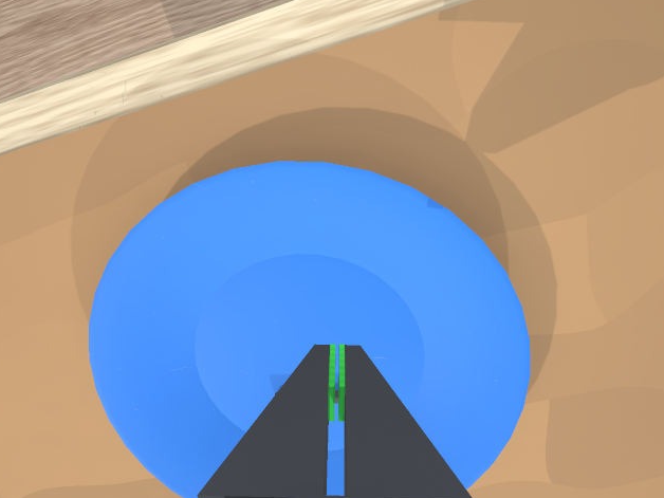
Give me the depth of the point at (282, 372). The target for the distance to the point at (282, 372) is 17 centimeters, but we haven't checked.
20.1 centimeters.

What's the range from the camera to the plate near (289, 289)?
18.4 centimeters.

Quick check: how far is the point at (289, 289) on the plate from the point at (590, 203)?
14.4 centimeters.

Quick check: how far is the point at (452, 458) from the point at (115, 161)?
22.3 centimeters.

